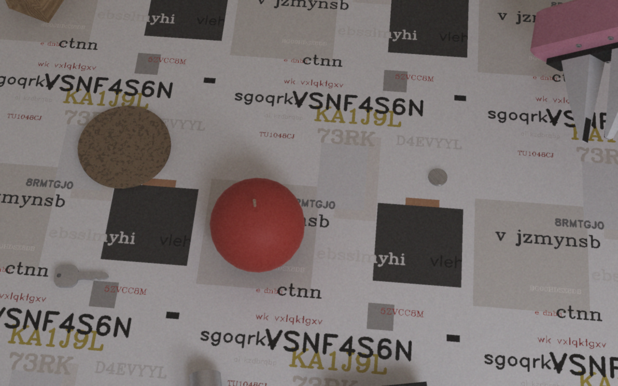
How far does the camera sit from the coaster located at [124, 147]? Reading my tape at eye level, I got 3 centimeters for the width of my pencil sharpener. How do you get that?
Real size ≈ 8.8 cm
Edge pixels: (79, 160), (169, 133)
Size in the image = √((169 − 79)² + (160 − 133)²) = 94 px
Focal length ≈ 1050 px
Depth = focal length × real size ÷ size in the image = 1050 × 8.8 ÷ 94 = 98.3 cm
